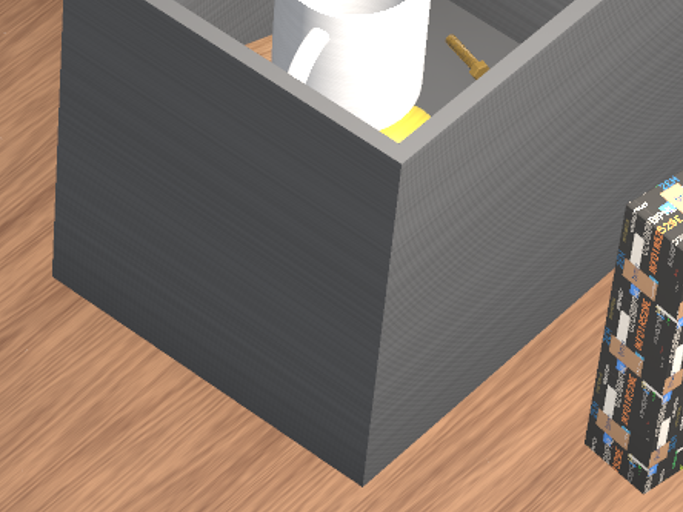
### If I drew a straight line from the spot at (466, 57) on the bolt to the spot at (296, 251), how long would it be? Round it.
I get 30 centimeters.

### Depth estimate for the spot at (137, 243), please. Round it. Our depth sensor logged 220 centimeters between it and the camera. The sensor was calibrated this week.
No need to estimate: it's 220 centimeters.

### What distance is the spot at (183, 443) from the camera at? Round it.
The camera is 220 centimeters from the spot at (183, 443).

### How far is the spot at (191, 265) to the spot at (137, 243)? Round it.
It comes to 4 centimeters.

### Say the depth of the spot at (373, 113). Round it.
Depth: 218 centimeters.

